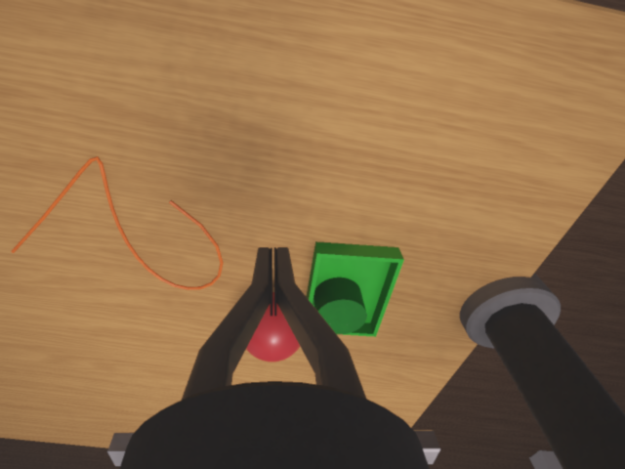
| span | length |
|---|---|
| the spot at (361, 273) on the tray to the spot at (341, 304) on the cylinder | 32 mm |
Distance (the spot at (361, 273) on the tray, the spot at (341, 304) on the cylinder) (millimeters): 32
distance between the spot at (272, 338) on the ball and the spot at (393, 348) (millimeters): 141
